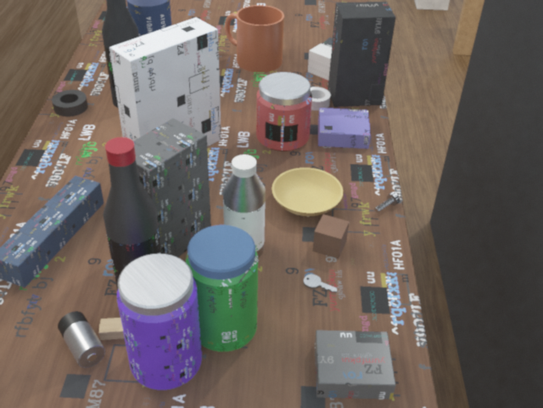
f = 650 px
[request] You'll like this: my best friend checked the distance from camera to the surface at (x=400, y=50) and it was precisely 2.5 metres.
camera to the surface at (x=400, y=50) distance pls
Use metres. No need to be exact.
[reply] 2.5
